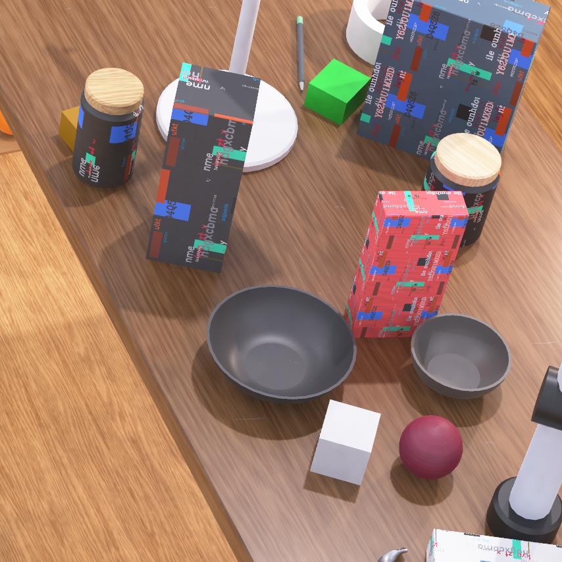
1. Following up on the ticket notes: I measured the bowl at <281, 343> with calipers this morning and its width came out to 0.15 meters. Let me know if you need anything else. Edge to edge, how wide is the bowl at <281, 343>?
0.15 meters
